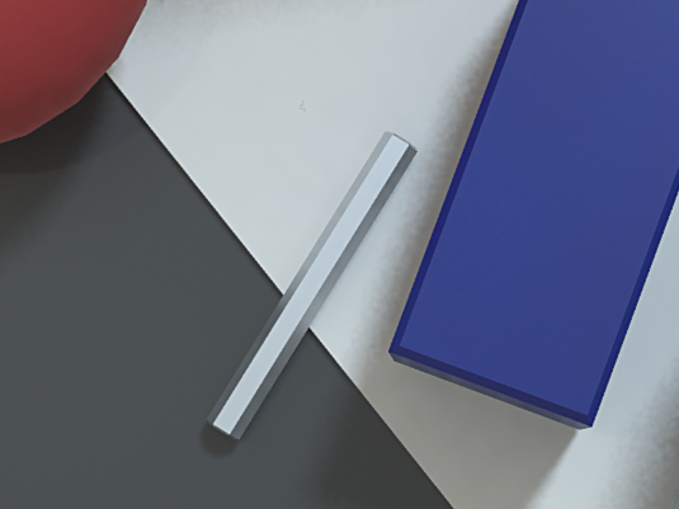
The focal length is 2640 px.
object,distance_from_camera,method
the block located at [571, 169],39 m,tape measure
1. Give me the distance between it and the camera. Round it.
I think there's been a mix-up: it looks like 39 centimeters, not 39 m.
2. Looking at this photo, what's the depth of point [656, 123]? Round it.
39 centimeters.
